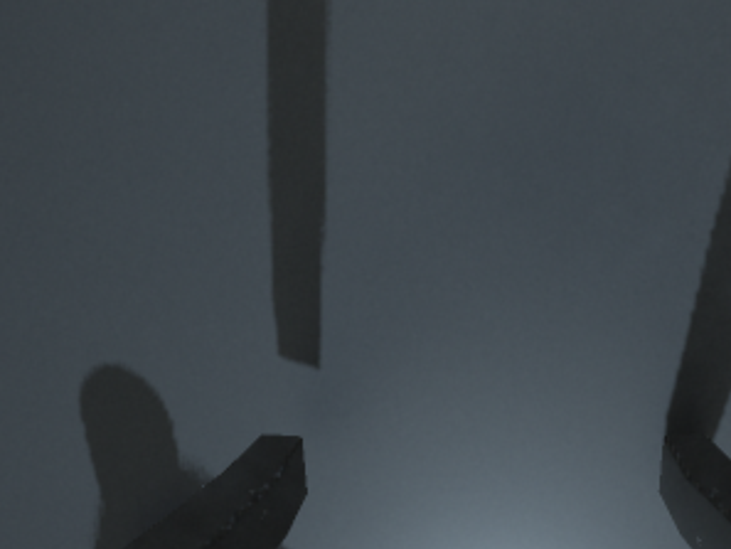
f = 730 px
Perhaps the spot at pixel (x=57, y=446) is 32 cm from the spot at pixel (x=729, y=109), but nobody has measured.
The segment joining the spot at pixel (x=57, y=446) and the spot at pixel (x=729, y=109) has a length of 16.1 cm.
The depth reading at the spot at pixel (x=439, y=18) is 11.4 cm.
